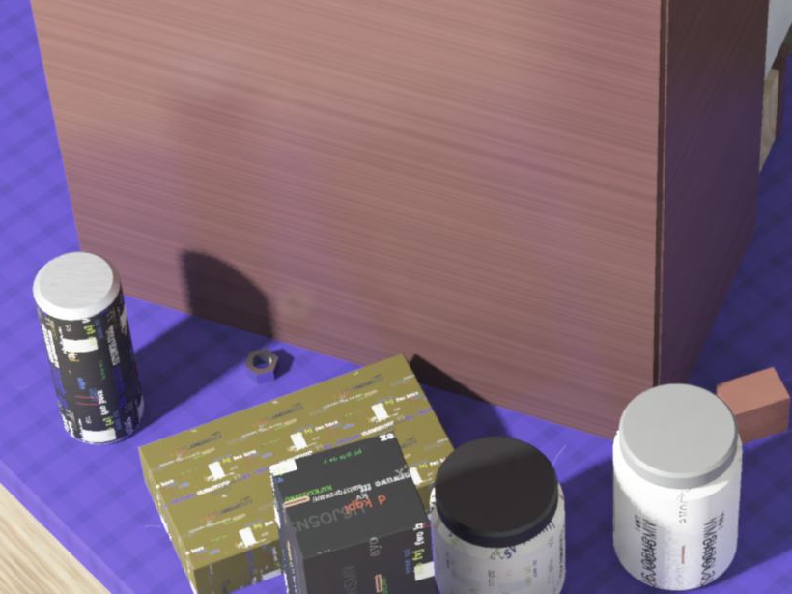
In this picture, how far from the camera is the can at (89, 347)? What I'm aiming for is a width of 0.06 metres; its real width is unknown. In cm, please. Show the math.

Physical span ≈ 5.3 cm
Edges: (47, 356), (131, 340)
Span in pixels = √((131 - 47)² + (356 - 340)²) = 86 px
Focal length ≈ 3030 px
Distance from the camera = focal length × physical span / span in pixels = 3030 × 5.3 / 86 = 186.7 cm
